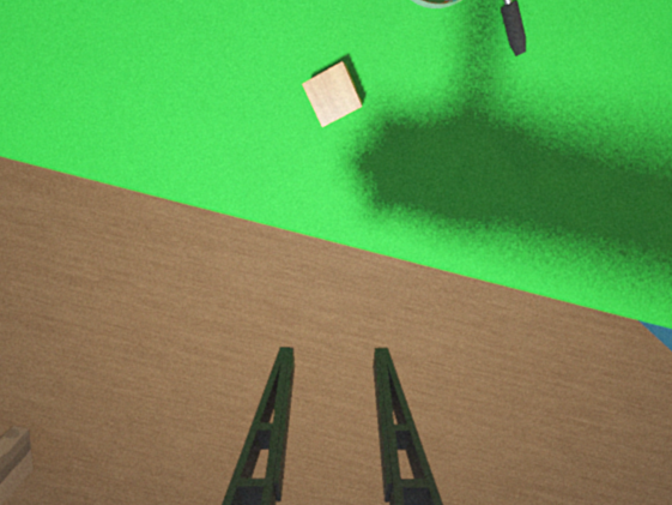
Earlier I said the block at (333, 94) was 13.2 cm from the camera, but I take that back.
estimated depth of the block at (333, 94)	24.8 cm
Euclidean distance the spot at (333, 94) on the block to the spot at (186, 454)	173.5 cm
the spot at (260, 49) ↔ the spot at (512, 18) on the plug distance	14.6 cm
